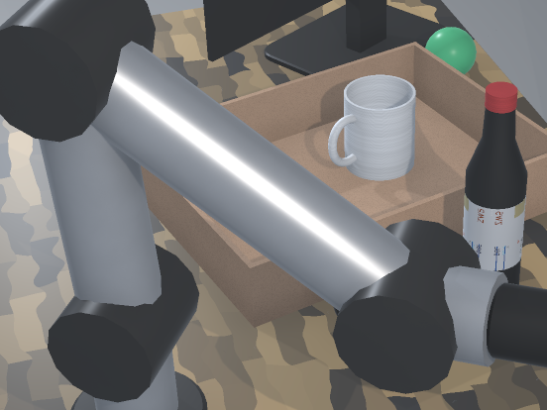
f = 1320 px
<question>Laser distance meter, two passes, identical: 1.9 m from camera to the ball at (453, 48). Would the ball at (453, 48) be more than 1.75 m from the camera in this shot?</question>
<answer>Yes</answer>
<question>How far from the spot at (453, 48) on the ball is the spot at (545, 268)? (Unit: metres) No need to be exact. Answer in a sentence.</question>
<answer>Measured point to point, the spot at (453, 48) on the ball and the spot at (545, 268) are 0.46 m apart.</answer>
